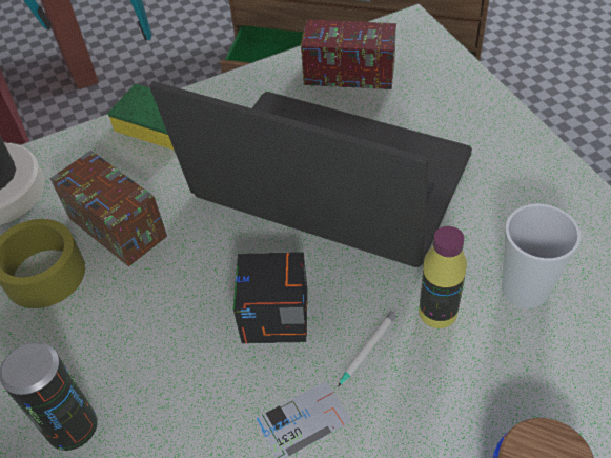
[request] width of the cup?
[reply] Roughly 6.8 cm.
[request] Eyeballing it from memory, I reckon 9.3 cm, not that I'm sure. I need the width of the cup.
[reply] Around 6.8 cm across.
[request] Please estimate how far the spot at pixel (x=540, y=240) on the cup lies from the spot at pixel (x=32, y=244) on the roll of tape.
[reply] ~60.3 cm
